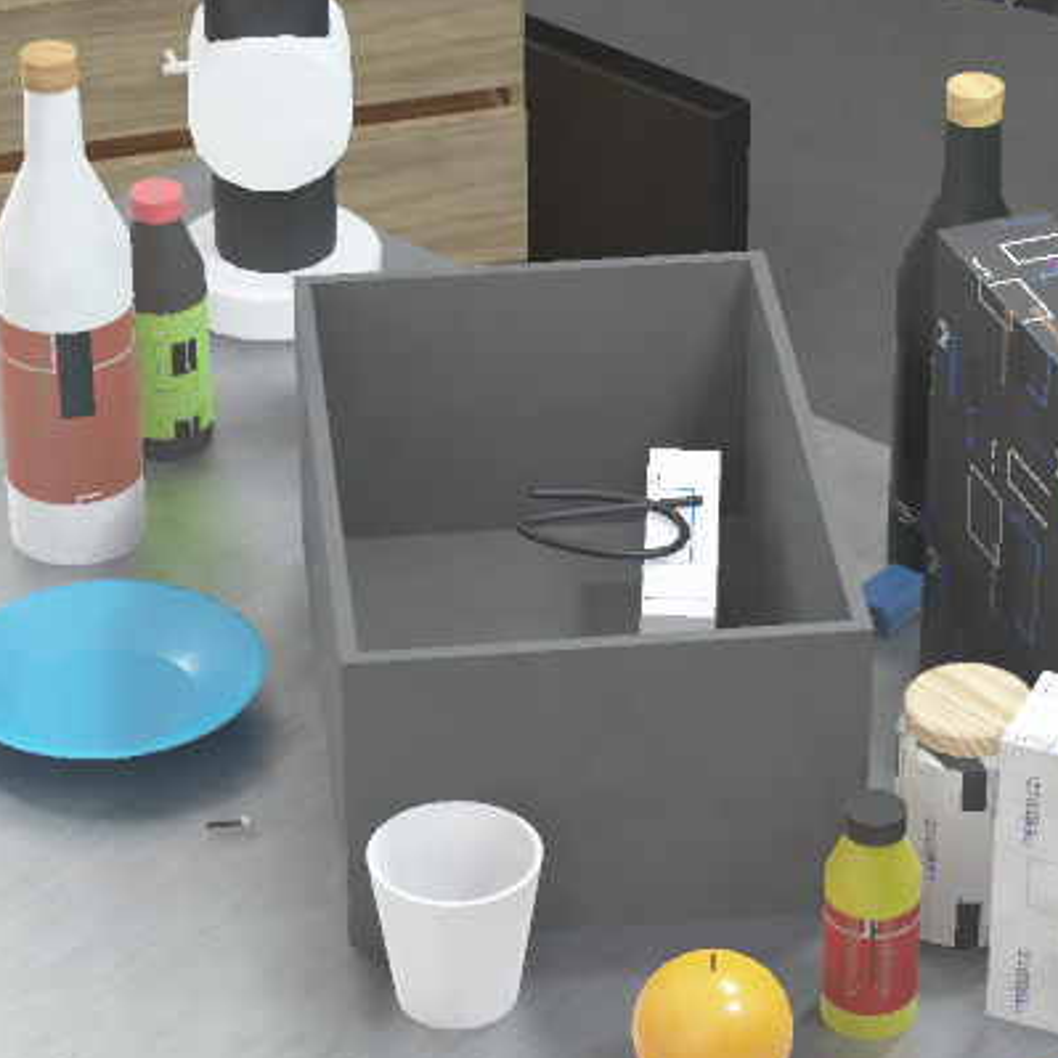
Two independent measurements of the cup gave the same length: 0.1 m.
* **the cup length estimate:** 0.1 m
